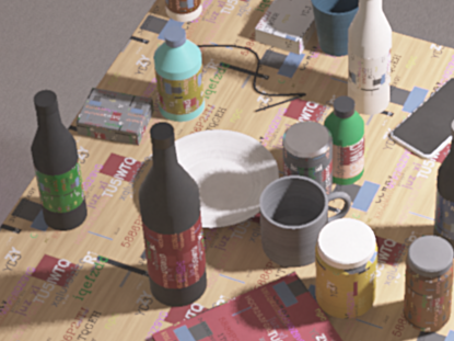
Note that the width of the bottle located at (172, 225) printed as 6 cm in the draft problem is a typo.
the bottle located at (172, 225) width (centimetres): 7
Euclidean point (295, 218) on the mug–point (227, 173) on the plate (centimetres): 13
